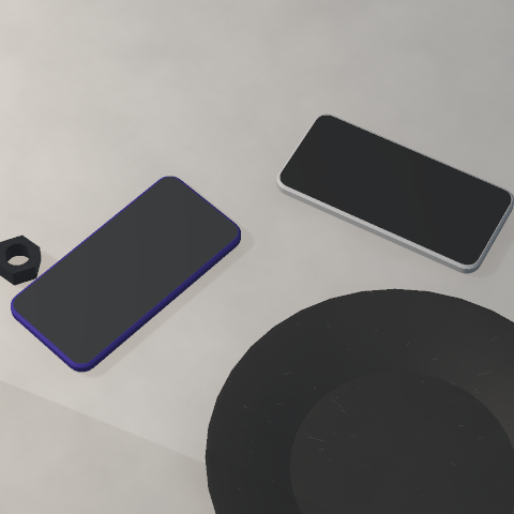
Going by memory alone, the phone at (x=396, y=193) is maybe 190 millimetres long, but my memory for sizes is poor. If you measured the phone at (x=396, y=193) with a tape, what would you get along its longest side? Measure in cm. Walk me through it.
Depth: about 119.4 cm
Endpoints: (295, 147), (496, 236)
Span in pixels = sqrt((496 - 295)^2 + (236 - 147)^2) = 220 px
Focal length: about 1870 px
Actual span = depth * span in pixels / focal length = 119.4 * 220 / 1870 = 14.0 cm
